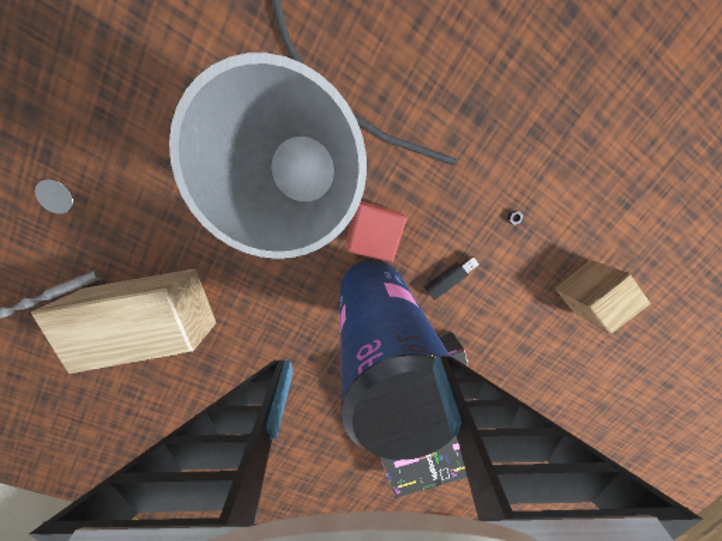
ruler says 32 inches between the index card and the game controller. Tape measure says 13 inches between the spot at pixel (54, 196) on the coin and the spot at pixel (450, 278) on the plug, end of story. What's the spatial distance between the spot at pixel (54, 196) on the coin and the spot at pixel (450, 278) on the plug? It comes to 13 inches.
